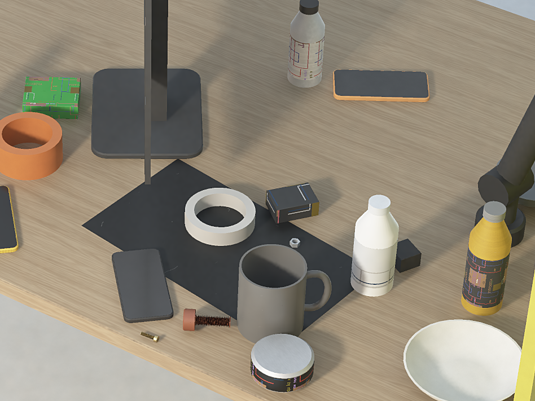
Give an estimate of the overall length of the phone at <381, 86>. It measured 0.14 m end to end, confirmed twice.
0.14 m

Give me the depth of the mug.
2.64 m

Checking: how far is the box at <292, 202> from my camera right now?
2.88 m

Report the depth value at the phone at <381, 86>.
3.11 m

